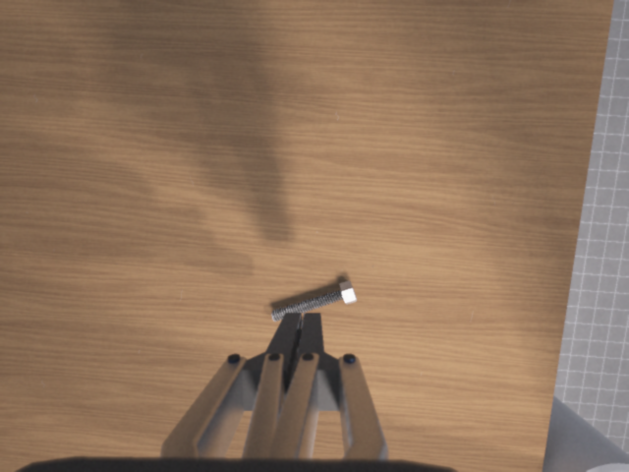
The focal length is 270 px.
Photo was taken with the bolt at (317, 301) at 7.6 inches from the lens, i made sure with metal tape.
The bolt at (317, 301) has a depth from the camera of 7.6 inches.
